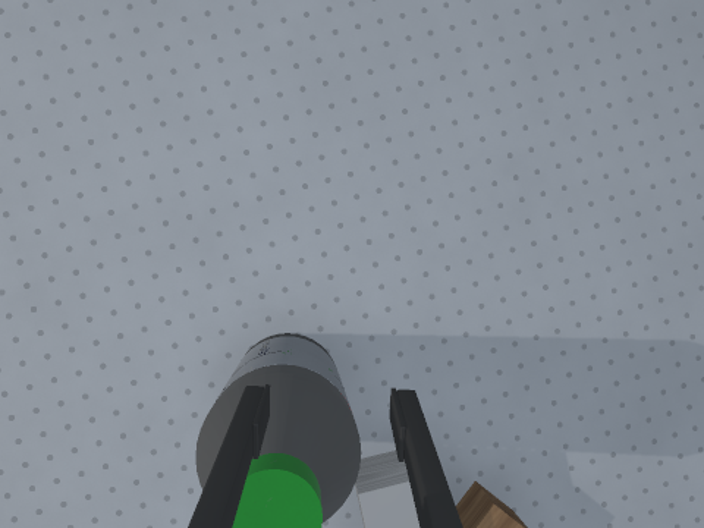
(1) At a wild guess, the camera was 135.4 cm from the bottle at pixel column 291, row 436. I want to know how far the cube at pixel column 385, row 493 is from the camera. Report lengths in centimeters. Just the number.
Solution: 27.4
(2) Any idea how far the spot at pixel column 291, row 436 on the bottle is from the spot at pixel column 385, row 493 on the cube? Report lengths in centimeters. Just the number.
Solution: 12.7
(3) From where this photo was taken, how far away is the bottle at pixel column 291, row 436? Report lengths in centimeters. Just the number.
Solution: 17.3
